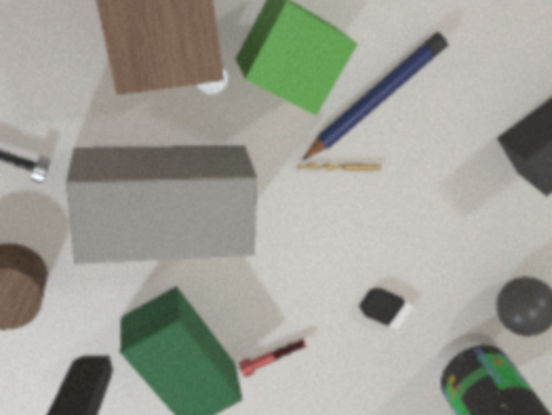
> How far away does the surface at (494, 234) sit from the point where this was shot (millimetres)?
roughly 477 mm
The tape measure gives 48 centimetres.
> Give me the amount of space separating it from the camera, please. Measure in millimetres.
480 mm
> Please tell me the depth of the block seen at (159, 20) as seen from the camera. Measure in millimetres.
roughly 339 mm
